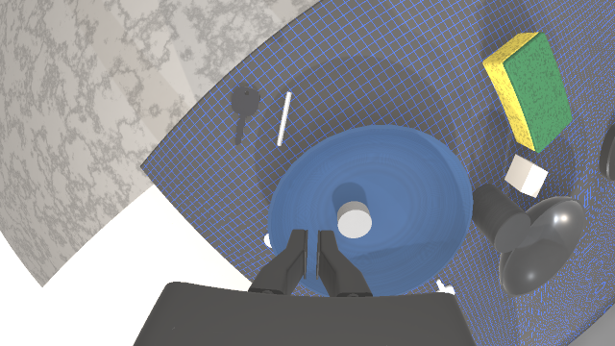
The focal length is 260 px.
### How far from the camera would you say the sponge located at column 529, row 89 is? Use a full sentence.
The sponge located at column 529, row 89 has a depth from the camera of 16.1 cm.

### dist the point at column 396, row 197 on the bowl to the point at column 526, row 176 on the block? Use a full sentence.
A string stretched from the point at column 396, row 197 on the bowl to the point at column 526, row 176 on the block would measure 14.4 cm.

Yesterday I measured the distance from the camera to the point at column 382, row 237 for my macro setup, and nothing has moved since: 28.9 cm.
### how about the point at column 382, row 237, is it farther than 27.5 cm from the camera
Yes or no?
Yes

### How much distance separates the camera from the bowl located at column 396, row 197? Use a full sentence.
The range from the camera to the bowl located at column 396, row 197 is 26.8 cm.

